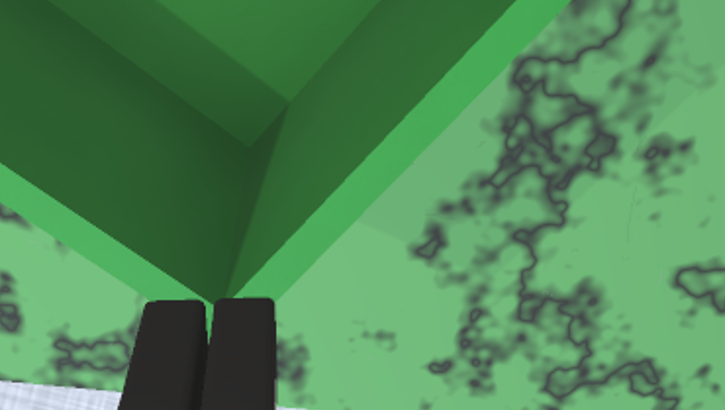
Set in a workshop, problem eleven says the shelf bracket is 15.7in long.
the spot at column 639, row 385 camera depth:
12.6in.
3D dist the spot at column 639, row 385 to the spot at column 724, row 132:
3.9in.
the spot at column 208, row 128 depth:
9.9in.
